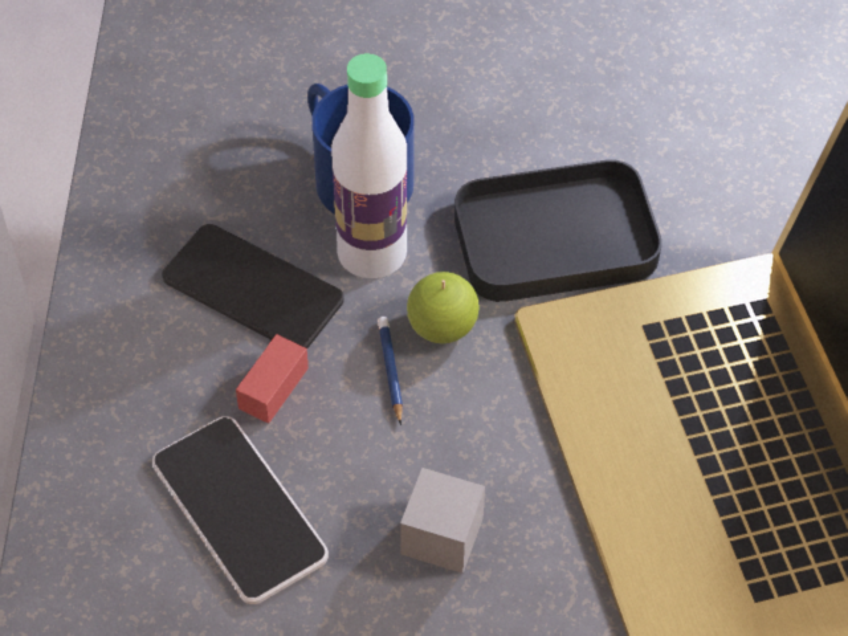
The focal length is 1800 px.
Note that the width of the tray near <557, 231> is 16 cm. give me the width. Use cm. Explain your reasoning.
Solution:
Physical span ≈ 16.0 cm (from the question)
So the width is 16.0 cm.
